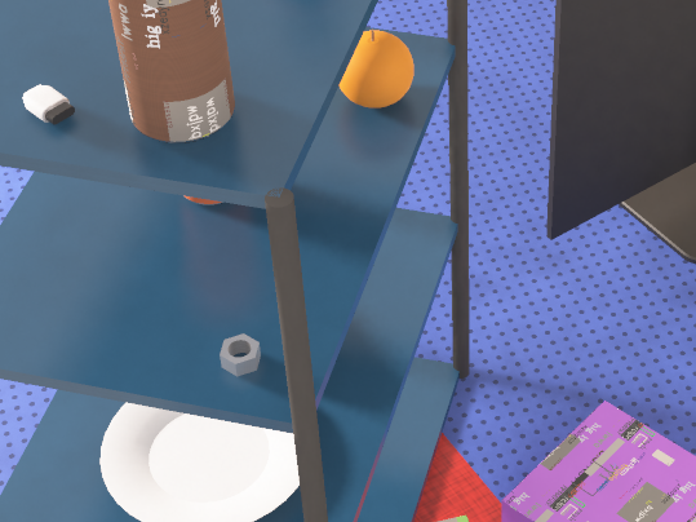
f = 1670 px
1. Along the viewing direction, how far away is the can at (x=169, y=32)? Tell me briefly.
39 in, roughly.
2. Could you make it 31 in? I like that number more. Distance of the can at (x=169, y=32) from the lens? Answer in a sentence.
The depth is 39 in.
